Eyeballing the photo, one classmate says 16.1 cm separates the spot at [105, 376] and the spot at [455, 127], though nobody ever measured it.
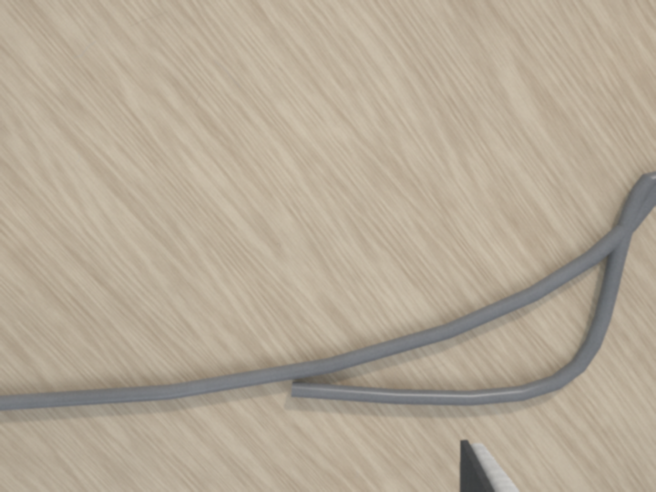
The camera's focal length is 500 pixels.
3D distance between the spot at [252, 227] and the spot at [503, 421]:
14.5 cm
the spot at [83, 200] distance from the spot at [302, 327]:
10.7 cm
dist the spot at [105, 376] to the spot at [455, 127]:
18.7 cm
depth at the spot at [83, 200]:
20.8 cm
